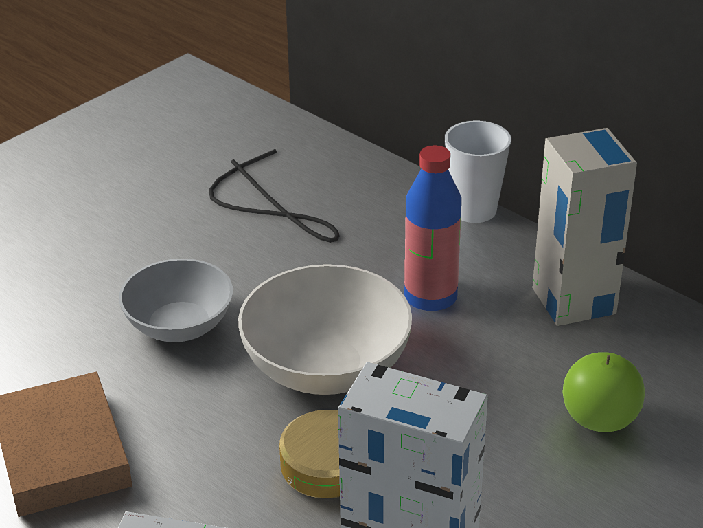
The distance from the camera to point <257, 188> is 1.62 meters.
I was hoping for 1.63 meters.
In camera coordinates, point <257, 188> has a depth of 1.62 meters.
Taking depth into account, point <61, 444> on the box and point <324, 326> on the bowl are 0.3 meters apart.
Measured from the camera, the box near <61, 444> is 1.25 meters away.
